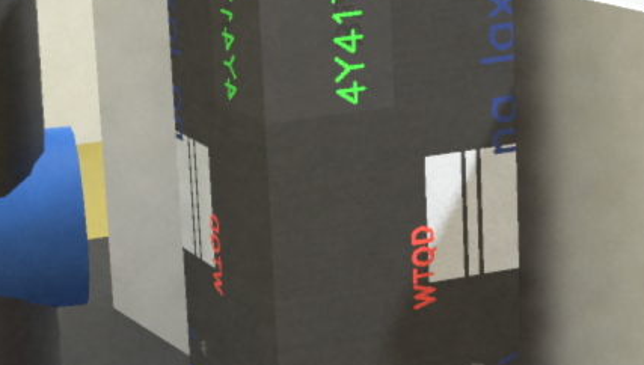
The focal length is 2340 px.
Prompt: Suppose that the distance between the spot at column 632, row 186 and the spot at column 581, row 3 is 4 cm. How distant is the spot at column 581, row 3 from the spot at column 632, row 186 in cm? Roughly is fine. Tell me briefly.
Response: It comes to 4 cm.

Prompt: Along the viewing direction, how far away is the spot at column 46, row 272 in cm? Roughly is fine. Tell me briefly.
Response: The depth is 56 cm.

